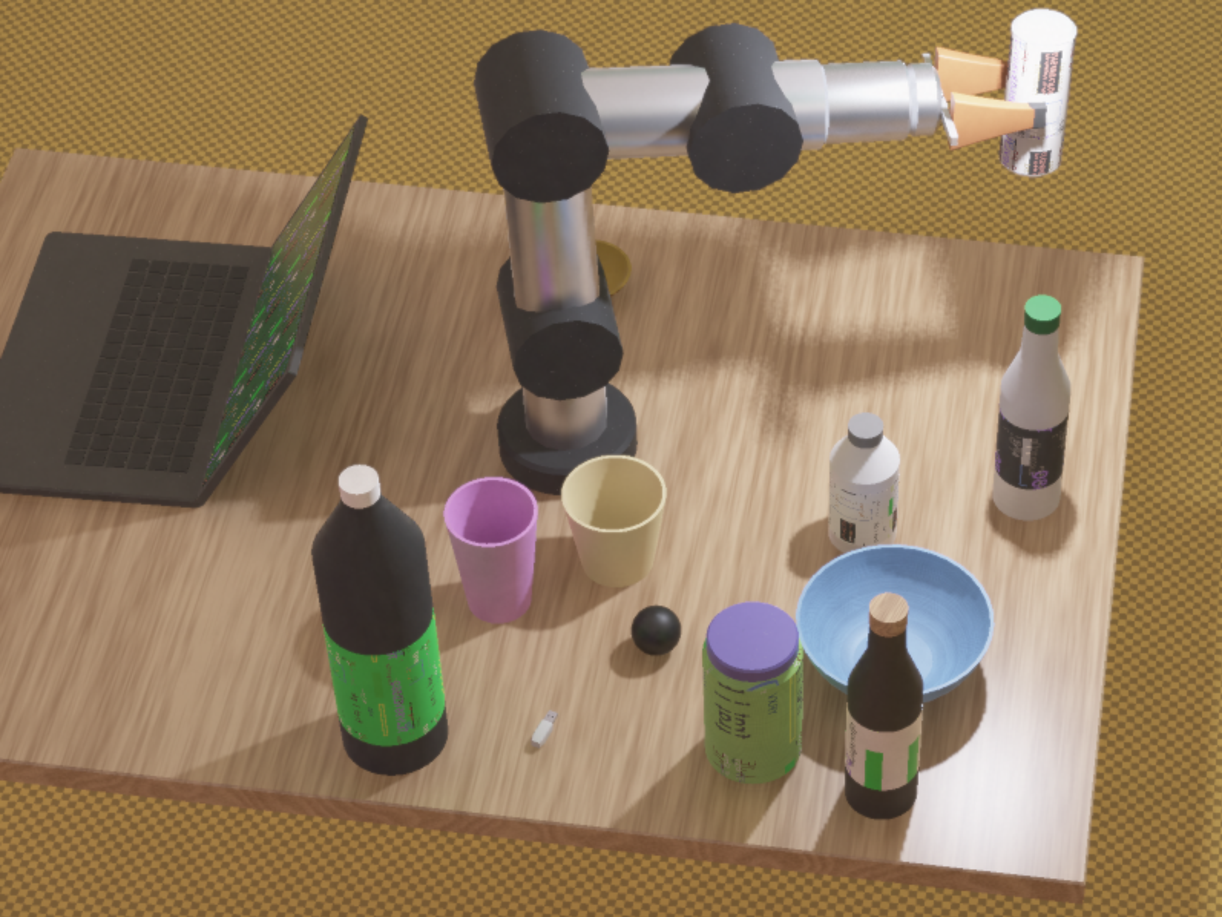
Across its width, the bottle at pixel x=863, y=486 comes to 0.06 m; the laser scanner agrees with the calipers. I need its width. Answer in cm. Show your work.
Real span = 6.0 cm (your figure)
Answer: 6.0 cm
